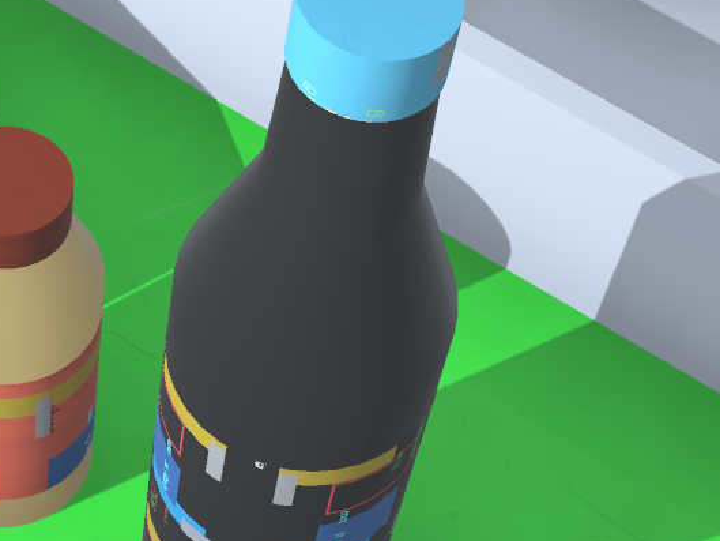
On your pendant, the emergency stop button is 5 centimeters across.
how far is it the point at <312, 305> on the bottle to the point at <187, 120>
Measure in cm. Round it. 24 centimeters
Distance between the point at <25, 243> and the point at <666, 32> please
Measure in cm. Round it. 28 centimeters
